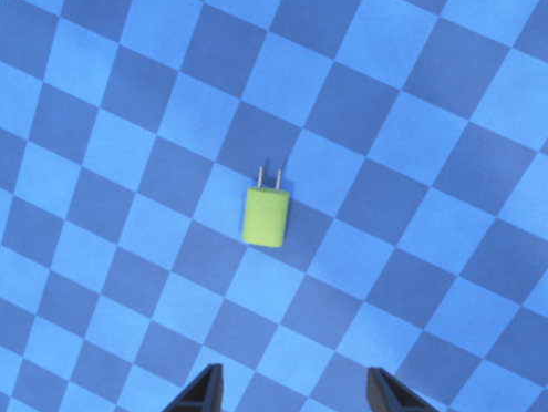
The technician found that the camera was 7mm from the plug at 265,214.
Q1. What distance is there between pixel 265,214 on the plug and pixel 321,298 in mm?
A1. 80mm.

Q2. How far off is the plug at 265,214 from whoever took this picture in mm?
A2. About 314mm, going by the photo. Is 7mm a typo?

